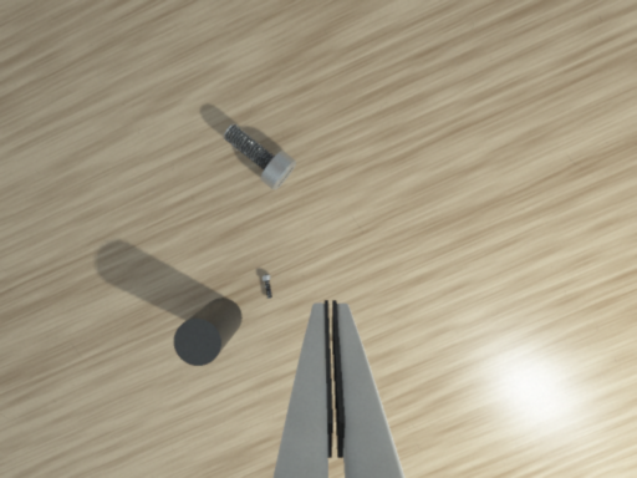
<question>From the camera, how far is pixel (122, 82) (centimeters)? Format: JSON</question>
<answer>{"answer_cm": 33.4}</answer>
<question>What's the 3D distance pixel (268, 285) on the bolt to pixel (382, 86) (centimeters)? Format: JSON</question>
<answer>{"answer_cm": 19.3}</answer>
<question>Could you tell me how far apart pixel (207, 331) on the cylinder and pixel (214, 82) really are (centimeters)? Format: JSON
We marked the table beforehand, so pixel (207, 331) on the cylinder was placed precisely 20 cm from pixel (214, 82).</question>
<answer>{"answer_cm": 20}</answer>
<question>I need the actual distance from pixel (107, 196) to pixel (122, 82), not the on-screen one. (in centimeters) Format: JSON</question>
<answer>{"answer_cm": 9.5}</answer>
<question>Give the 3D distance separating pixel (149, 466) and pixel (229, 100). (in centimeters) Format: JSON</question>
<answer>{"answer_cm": 32.8}</answer>
